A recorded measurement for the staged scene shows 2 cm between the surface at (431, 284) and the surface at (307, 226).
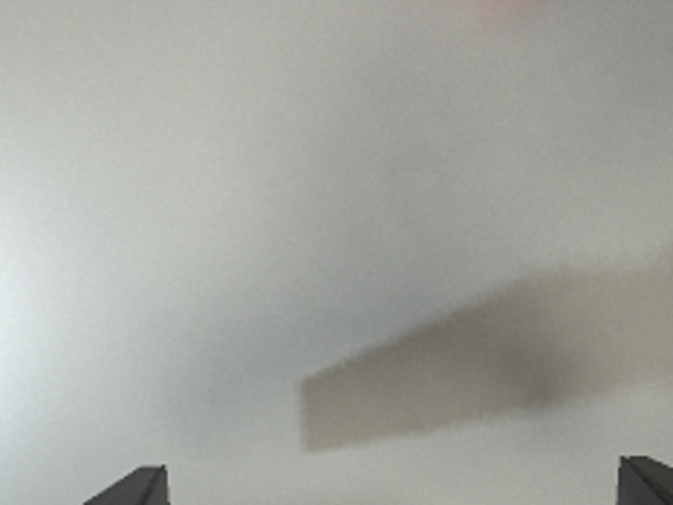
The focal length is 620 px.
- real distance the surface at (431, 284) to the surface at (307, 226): 2 cm
